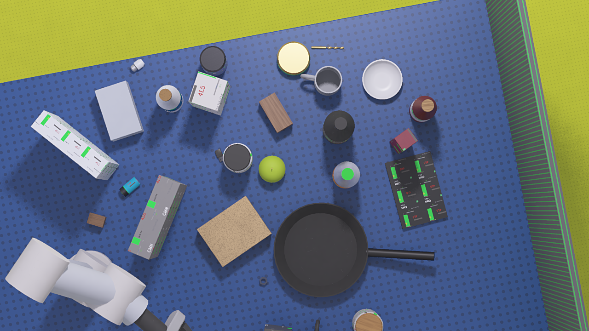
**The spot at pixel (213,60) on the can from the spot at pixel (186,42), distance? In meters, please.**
~0.82 m

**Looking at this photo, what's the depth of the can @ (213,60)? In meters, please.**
~4.32 m

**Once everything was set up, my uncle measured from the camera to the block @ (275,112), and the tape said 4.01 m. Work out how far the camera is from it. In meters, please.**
4.01 m

